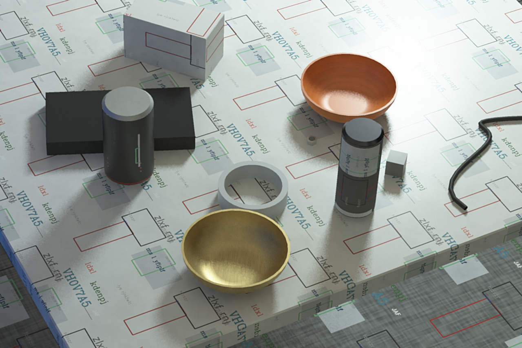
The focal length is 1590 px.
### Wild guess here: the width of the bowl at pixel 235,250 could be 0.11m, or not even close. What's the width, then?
0.13m

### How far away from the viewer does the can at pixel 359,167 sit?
1.99m

